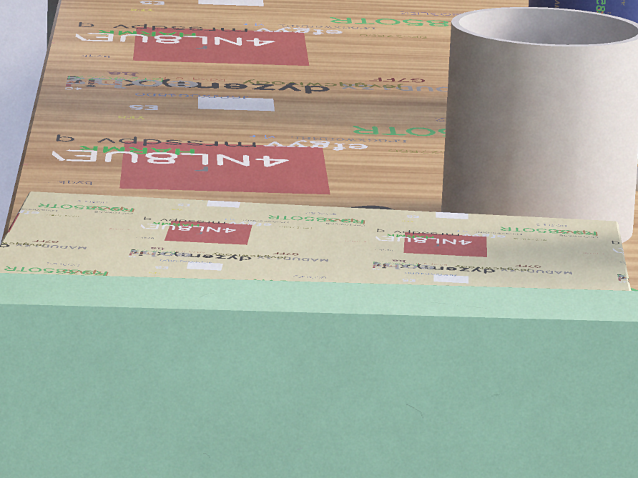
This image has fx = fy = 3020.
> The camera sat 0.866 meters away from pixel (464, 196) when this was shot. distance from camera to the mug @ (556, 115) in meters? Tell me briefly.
0.848 meters from the camera.
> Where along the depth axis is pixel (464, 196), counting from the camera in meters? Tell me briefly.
0.866 meters from the camera.
